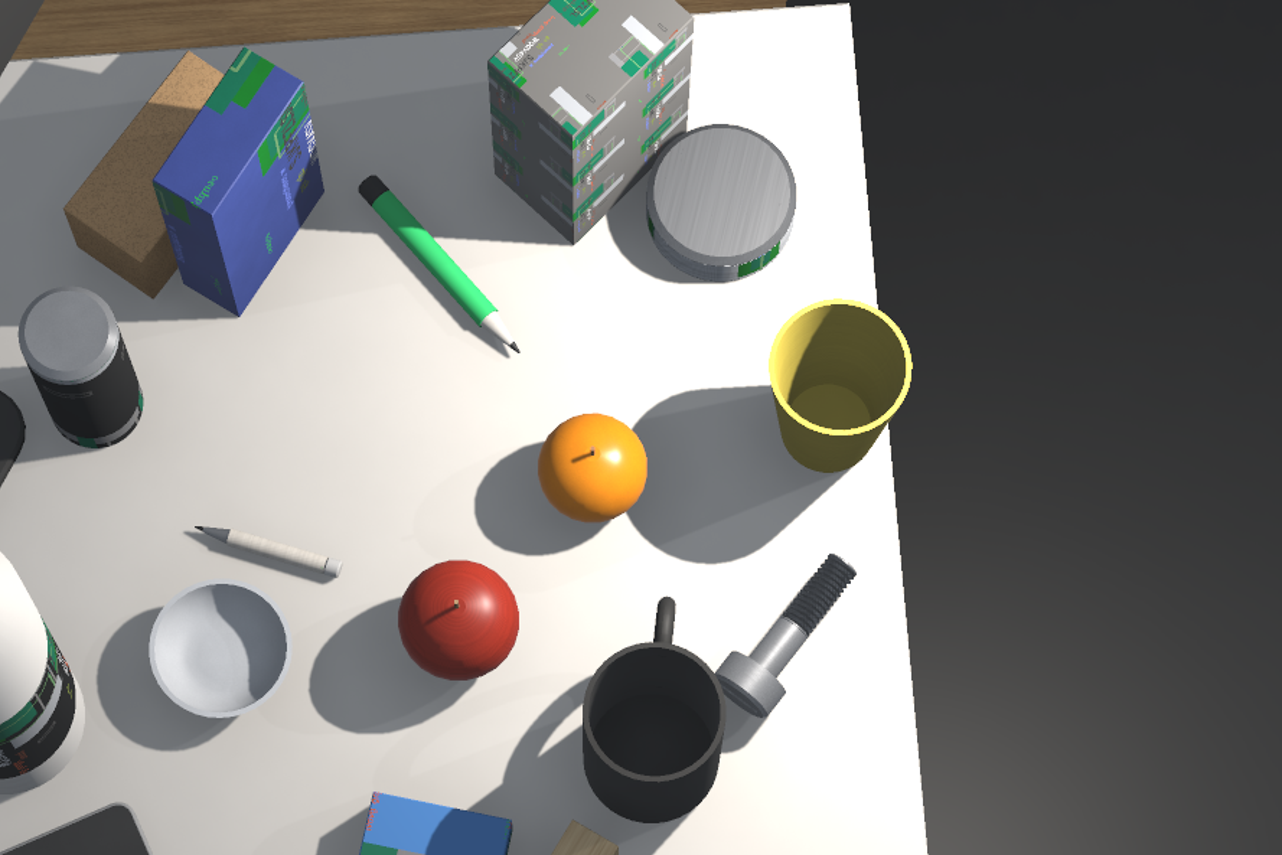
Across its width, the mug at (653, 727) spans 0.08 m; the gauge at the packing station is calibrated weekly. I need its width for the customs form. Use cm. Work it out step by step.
Actual size = 8.0 cm (as stated)
No estimate is needed, so the answer is 8.0 cm.
